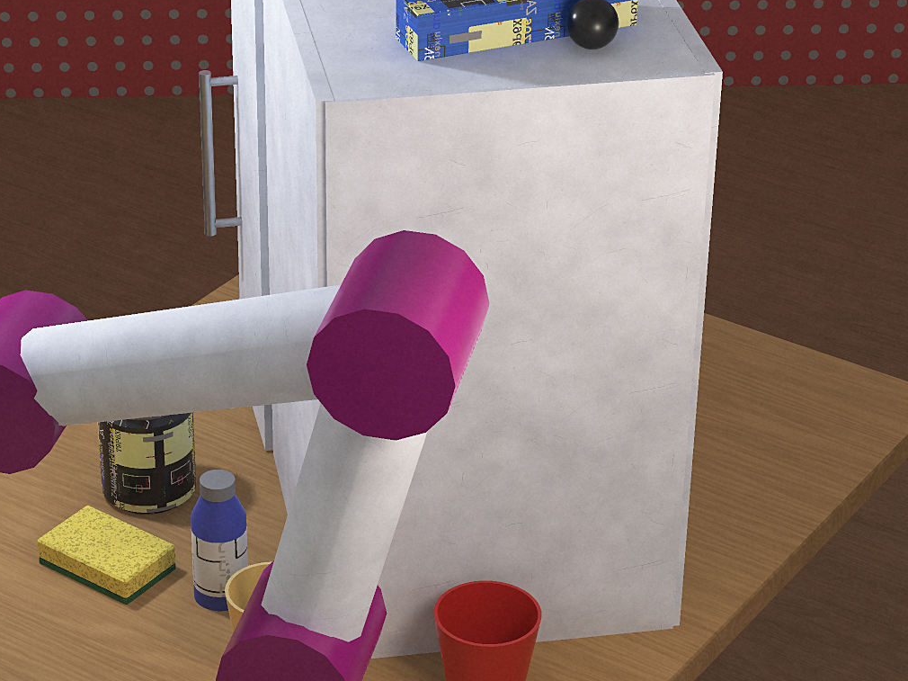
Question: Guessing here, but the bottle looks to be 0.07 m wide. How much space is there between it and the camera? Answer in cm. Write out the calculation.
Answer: Actual size: about 4.7 cm
Opposite edges: (191, 541), (246, 539)
Size in the image = sqrt((246 - 191)^2 + (541 - 539)^2) = 55 px
Focal length: about 2590 px
Depth = focal length * actual size / size in the image = 2590 * 4.7 / 55 = 221.3 cm
